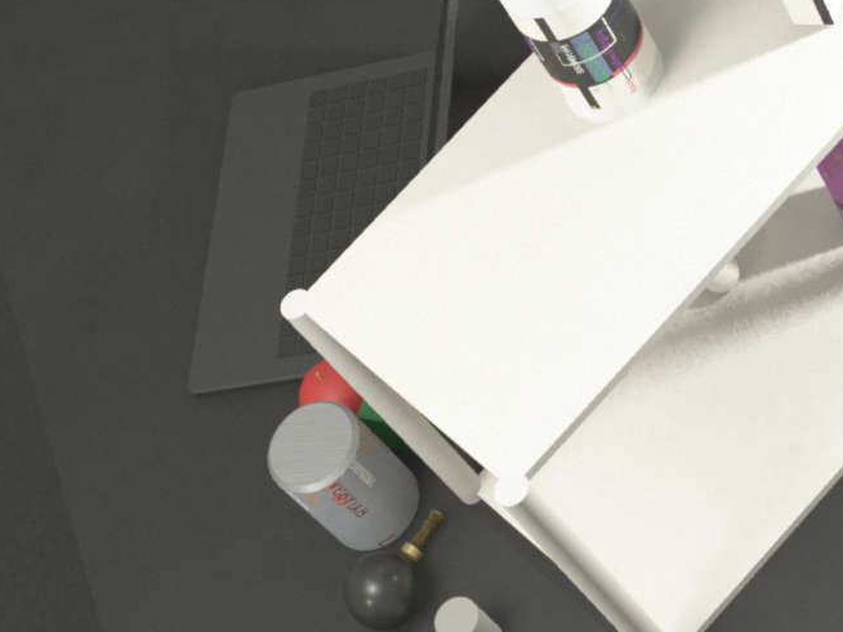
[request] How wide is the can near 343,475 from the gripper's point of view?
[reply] Roughly 0.07 m.
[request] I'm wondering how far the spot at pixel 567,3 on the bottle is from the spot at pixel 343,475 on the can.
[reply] Roughly 0.43 m.
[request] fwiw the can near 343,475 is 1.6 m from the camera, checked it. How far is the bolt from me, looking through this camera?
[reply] Roughly 1.66 m.
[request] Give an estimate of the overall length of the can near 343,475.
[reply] Roughly 0.13 m.
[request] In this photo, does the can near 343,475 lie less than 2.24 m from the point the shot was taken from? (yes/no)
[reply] Yes.
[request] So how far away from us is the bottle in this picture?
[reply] Roughly 1.33 m.
